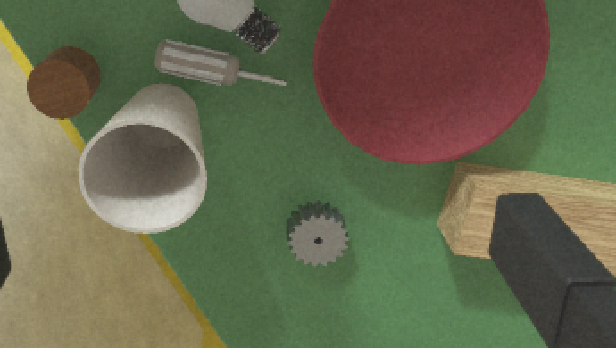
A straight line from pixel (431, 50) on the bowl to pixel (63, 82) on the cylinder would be 264 mm long.
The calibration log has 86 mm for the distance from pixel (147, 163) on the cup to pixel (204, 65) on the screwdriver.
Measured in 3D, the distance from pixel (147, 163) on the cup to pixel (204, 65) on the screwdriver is 86 mm.
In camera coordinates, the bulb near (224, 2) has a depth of 356 mm.
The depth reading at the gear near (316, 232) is 470 mm.
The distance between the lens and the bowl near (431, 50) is 428 mm.
